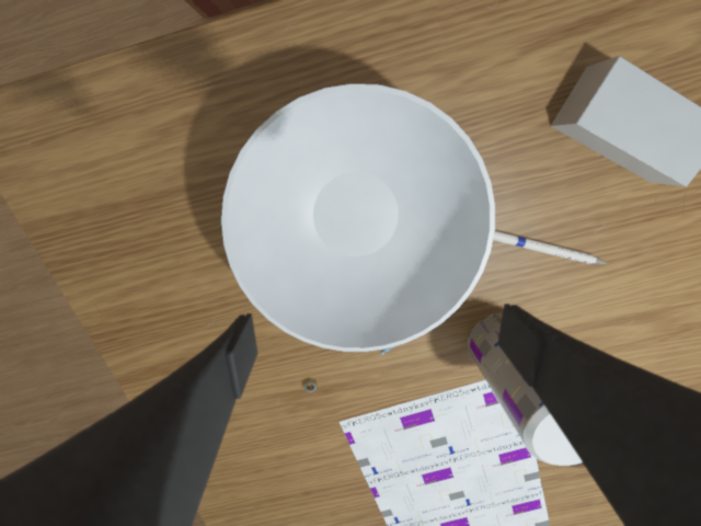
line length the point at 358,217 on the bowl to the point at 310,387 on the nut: 19.7 cm.
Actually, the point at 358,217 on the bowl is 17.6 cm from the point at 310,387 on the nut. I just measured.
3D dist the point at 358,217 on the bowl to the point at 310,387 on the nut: 17.6 cm.
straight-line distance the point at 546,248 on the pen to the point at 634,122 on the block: 10.1 cm.
